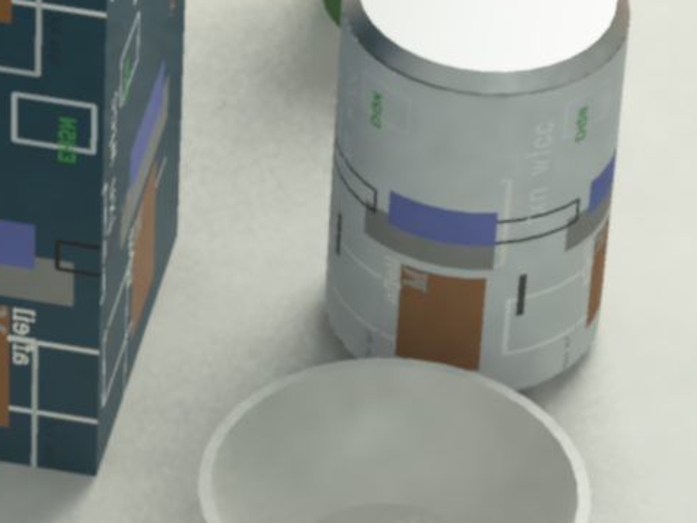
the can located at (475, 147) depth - 132 cm
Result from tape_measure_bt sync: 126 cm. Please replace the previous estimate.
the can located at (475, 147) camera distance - 126 cm
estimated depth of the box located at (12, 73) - 121 cm
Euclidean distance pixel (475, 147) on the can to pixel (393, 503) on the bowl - 9 cm
